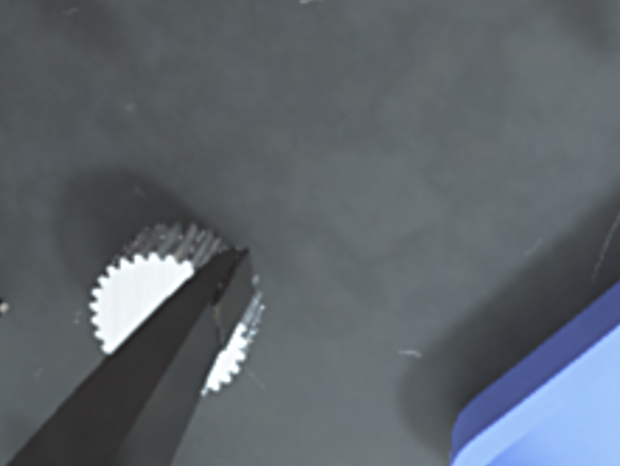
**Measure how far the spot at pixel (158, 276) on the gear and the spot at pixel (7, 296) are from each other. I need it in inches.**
approx. 2.5 inches

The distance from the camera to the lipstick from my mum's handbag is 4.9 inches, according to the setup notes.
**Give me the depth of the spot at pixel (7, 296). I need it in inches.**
approx. 9.8 inches

